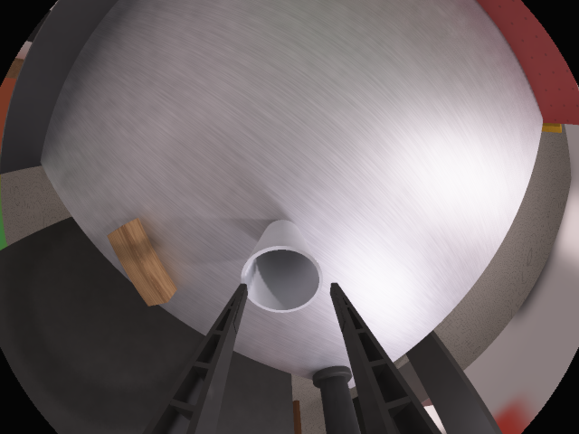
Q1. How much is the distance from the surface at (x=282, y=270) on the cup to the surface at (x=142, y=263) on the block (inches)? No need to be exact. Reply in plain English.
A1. My estimate is 8 inches.

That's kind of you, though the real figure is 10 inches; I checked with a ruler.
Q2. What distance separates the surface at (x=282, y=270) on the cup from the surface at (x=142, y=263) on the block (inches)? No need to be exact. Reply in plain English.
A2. I get 10 inches.

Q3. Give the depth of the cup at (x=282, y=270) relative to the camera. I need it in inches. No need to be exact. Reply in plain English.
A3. It's 11 inches away.

